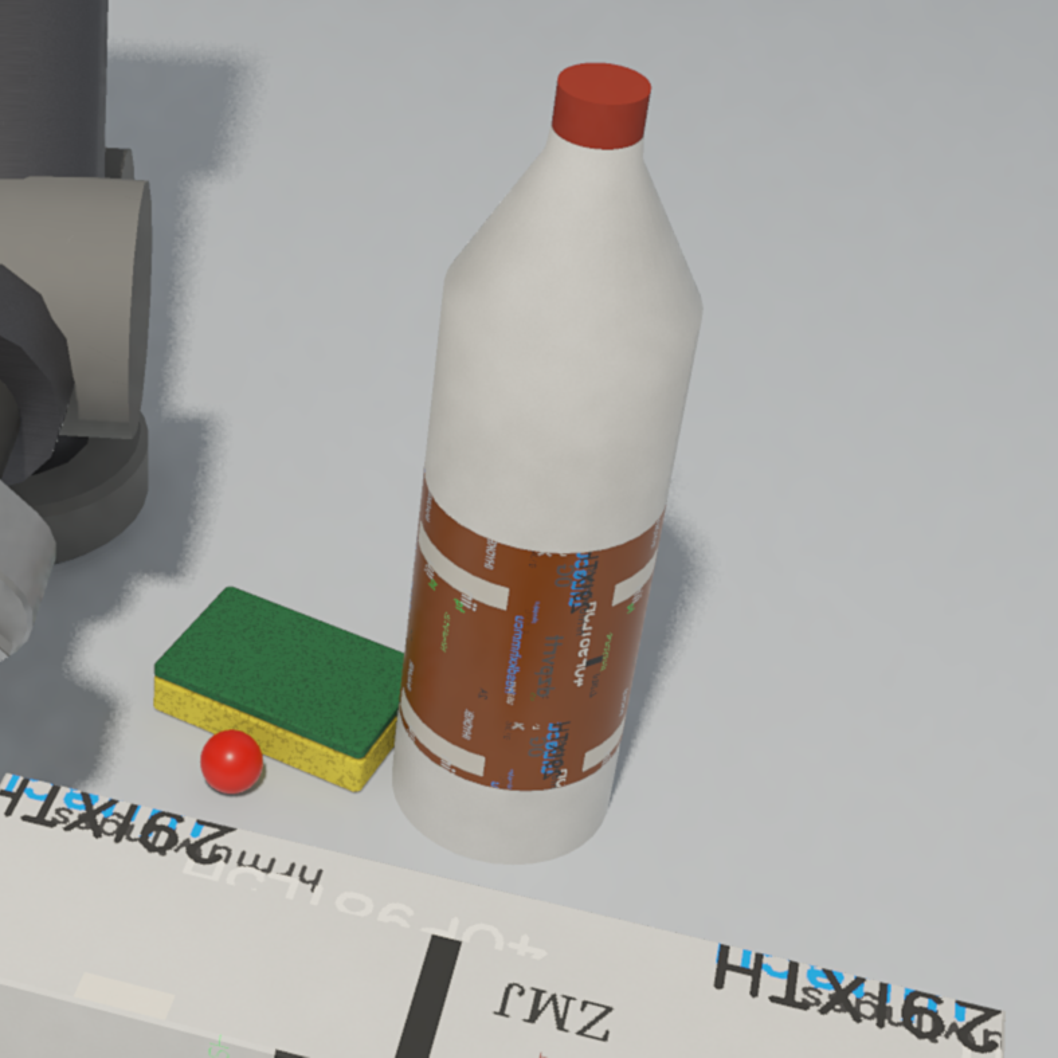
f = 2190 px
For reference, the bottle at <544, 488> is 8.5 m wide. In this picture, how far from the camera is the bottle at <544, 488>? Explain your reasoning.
8.5 m can't be right, so I'll go by the picture.
True span ≈ 8.5 cm
Edges: (427, 439), (668, 485)
Span in pixels = √((668 - 427)² + (485 - 439)²) = 245 px
Distance from the camera = focal length × true span / span in pixels = 2190 × 8.5 / 245 = 76.0 cm
